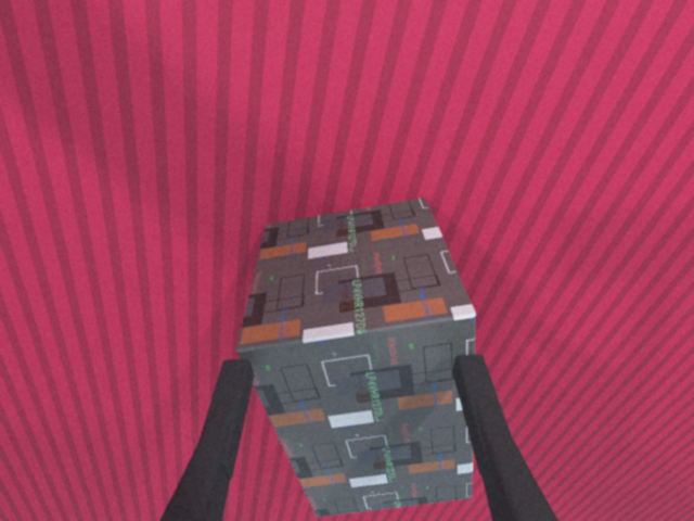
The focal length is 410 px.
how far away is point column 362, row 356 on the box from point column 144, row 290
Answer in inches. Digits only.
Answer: 6.2
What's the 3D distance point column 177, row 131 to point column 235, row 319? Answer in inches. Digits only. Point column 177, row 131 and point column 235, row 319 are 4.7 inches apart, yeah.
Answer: 4.7
